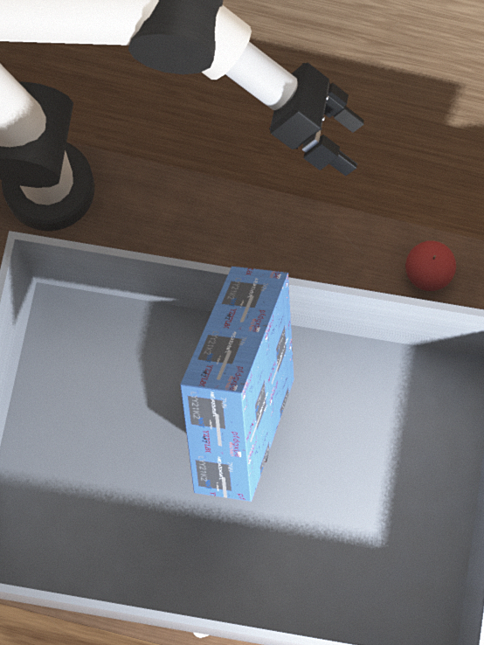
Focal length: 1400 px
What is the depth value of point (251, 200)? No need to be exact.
~6 ft
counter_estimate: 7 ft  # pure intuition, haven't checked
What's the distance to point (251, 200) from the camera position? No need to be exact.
~6 ft
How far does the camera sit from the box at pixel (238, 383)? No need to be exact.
~5 ft
